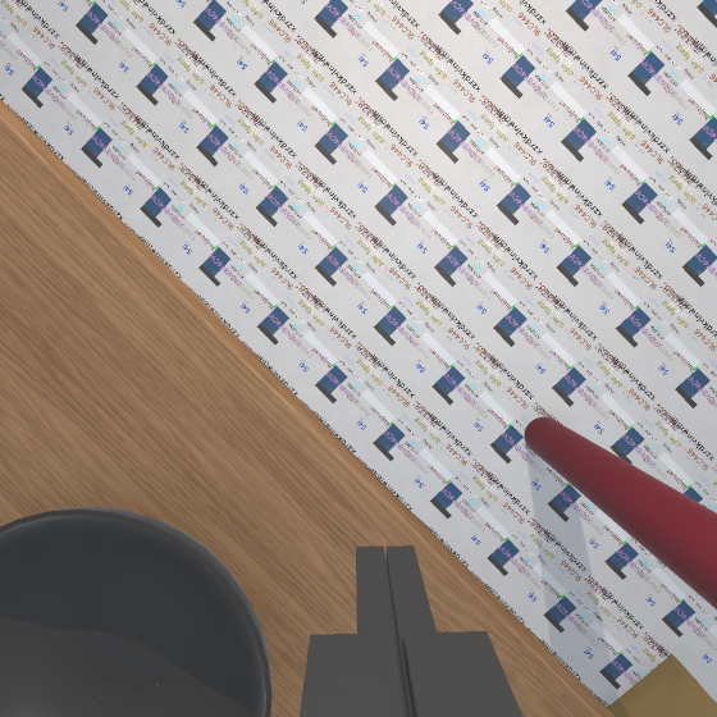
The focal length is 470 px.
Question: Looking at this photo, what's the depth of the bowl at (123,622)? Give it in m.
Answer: approximately 0.299 meters

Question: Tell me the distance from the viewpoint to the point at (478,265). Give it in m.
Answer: approximately 1.101 meters

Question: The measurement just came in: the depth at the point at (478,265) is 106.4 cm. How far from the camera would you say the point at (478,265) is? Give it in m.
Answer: 1.064 meters

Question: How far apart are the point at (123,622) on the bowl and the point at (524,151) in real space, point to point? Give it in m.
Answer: approximately 1.102 meters

